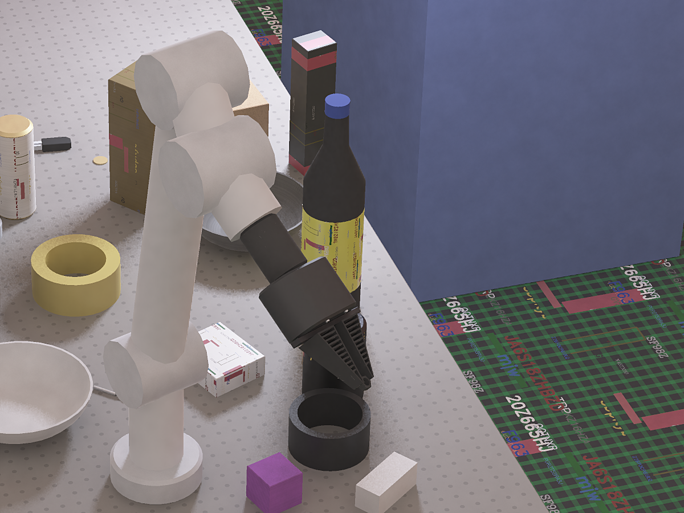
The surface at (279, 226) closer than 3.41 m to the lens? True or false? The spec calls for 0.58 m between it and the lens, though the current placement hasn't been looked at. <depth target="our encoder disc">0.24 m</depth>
True
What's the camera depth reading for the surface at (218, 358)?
Roughly 3.26 m
